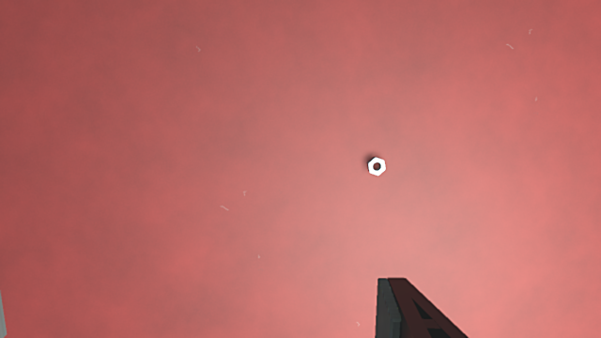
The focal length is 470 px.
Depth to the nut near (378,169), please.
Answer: 392 millimetres
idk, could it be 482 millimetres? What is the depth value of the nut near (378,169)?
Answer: 392 millimetres
